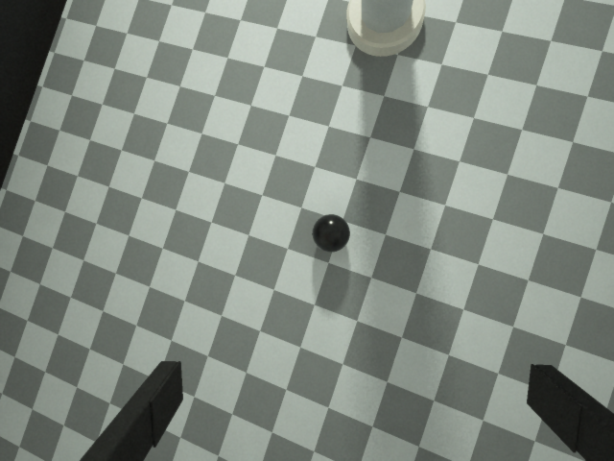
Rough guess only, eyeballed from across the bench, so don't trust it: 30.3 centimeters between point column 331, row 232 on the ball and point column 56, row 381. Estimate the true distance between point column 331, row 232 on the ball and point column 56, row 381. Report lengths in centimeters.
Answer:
42 centimeters
